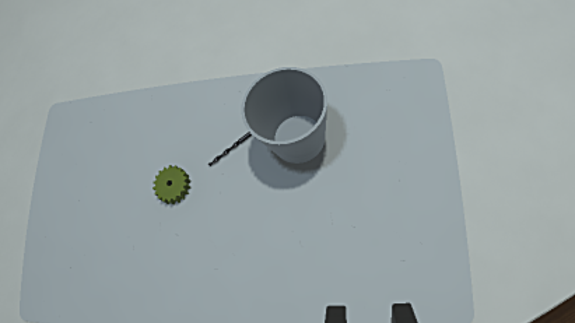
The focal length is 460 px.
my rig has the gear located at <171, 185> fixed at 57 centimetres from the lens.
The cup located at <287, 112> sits 57 centimetres from the camera.
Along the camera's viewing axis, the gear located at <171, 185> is 57 centimetres out.
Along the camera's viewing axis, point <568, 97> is 52 centimetres out.
